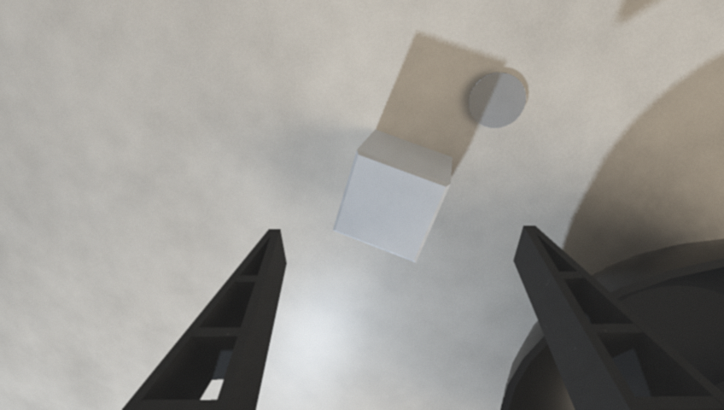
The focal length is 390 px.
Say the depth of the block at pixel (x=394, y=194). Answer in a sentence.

Relative to the camera, the block at pixel (x=394, y=194) sits at a depth of 15.1 centimetres.

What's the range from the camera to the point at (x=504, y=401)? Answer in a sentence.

The distance between the lens and the point at (x=504, y=401) is 15.4 centimetres.

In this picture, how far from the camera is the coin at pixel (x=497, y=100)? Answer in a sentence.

The depth at the coin at pixel (x=497, y=100) is 16.3 centimetres.

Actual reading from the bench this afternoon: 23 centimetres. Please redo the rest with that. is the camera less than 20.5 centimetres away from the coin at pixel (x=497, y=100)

No.

